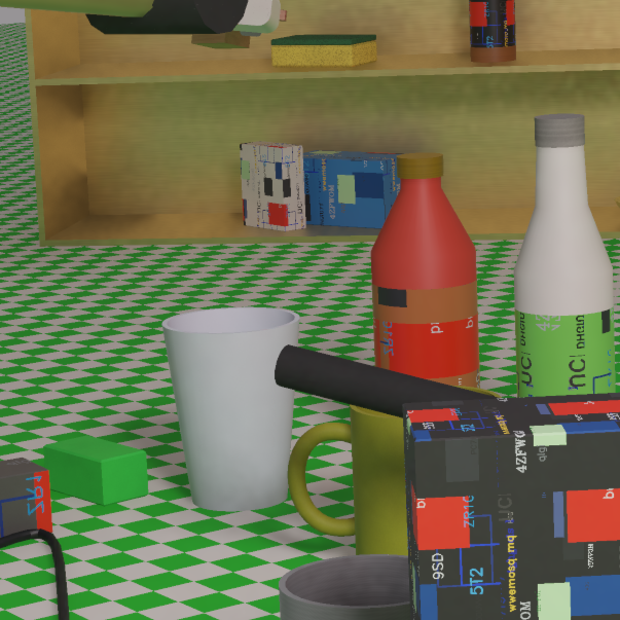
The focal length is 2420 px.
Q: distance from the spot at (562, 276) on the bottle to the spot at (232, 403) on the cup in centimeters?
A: 21.2
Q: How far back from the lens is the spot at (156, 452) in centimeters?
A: 163.1
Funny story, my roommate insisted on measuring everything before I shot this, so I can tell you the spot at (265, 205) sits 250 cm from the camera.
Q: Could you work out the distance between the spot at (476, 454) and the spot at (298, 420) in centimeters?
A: 80.8
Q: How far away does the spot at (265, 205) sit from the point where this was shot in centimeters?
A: 250
